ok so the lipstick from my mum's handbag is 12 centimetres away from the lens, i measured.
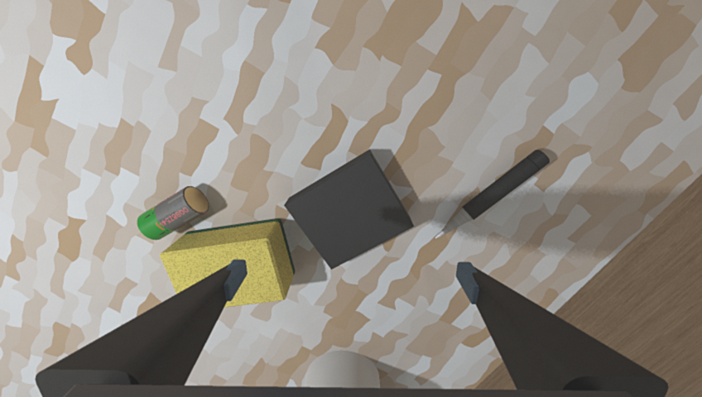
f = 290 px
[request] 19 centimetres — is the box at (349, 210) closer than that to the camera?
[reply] No.
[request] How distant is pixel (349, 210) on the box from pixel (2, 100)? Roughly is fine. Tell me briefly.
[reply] Straight-line distance, pixel (349, 210) on the box to pixel (2, 100): 29 centimetres.
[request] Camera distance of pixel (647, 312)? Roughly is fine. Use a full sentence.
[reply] The depth of pixel (647, 312) is 137 centimetres.
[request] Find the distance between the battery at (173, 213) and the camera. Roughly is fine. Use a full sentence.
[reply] The camera is separated from the battery at (173, 213) by 23 centimetres.
